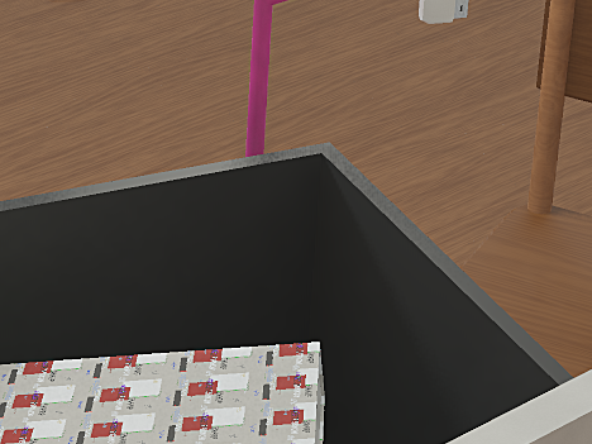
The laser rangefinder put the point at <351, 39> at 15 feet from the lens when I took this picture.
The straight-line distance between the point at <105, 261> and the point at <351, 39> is 9 feet.
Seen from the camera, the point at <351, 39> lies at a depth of 15 feet.
